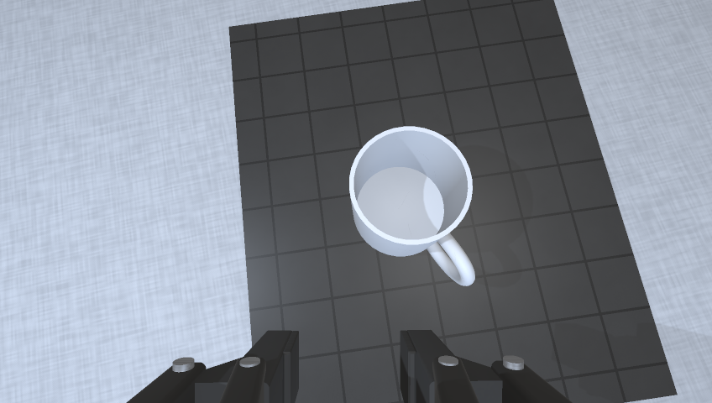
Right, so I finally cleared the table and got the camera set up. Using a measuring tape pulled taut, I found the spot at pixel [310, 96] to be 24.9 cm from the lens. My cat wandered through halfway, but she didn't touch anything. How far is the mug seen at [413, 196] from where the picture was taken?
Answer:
Depth: 22.9 cm.
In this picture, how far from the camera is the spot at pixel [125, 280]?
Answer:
Depth: 22.5 cm.
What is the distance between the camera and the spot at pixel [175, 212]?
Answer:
The depth is 23.4 cm.
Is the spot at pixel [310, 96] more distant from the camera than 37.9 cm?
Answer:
no
